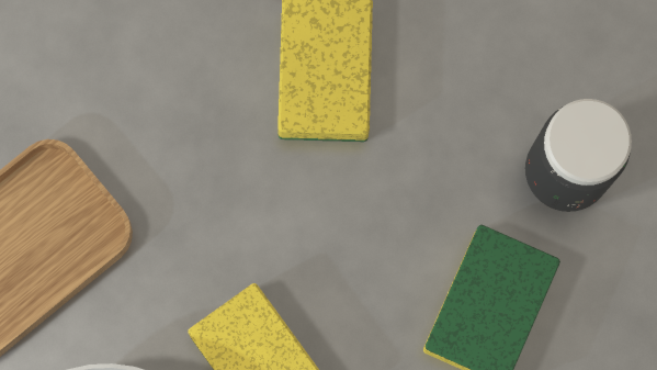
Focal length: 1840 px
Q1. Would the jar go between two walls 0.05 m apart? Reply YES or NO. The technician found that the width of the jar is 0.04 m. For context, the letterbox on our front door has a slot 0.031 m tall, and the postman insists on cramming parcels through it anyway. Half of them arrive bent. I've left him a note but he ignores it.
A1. YES

